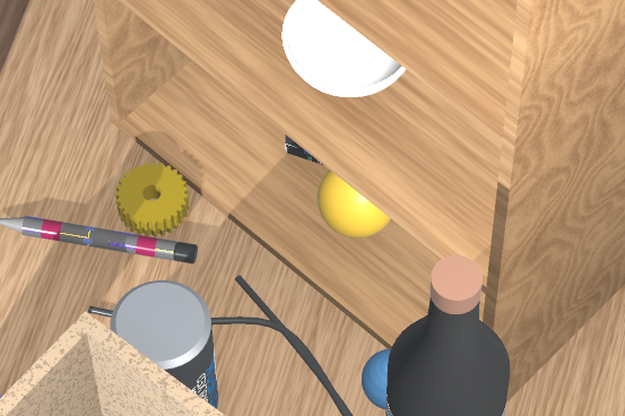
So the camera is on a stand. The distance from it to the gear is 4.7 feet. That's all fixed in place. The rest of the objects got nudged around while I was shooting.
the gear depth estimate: 4.7 feet
